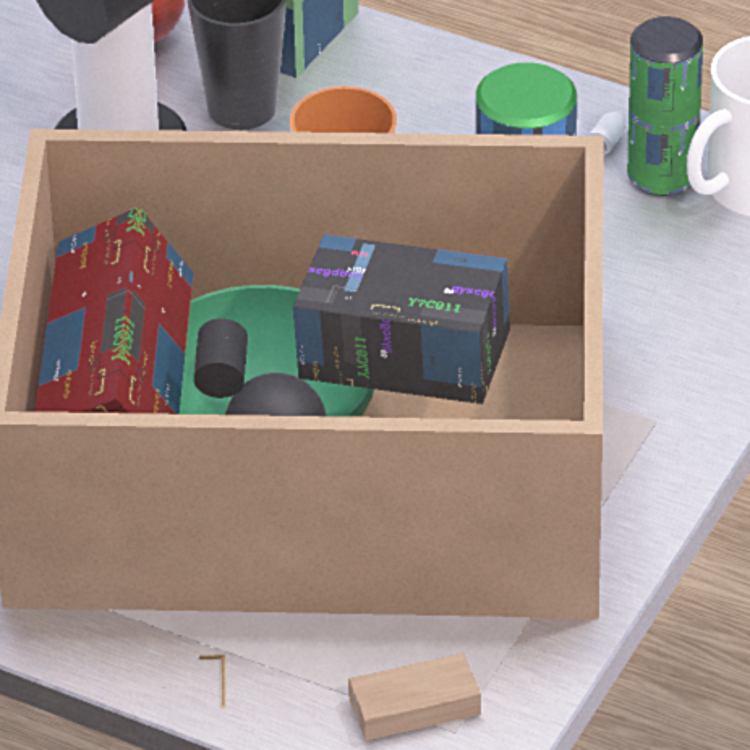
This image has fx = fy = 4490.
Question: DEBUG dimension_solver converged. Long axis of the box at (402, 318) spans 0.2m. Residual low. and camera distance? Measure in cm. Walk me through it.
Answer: Real size ≈ 20.0 cm, as given
Opposite edges: (294, 304), (507, 333)
Size in pixels = √((507 - 294)² + (333 - 304)²) = 215 px
Distance from the camera = focal length · real size / size in pixels = 4490 · 20.0 / 215 = 417.7 cm
